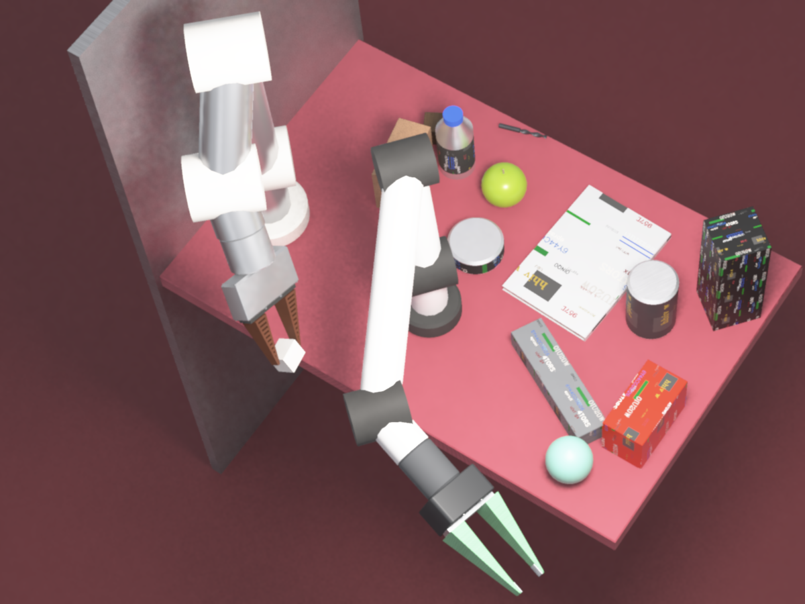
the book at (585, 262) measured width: 0.15 meters.
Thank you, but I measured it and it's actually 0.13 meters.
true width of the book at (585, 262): 0.13 meters.
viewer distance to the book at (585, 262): 2.59 meters.
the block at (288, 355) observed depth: 2.4 meters.
